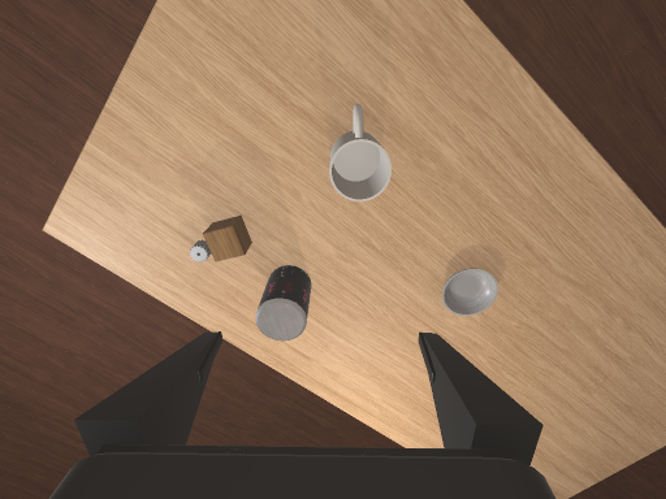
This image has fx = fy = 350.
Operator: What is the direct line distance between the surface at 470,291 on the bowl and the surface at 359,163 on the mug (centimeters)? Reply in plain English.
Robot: The segment joining the surface at 470,291 on the bowl and the surface at 359,163 on the mug has a length of 29.3 cm.
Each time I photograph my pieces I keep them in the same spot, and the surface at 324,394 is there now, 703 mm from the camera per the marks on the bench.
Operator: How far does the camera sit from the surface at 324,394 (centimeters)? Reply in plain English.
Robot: The range from the camera to the surface at 324,394 is 70.3 cm.
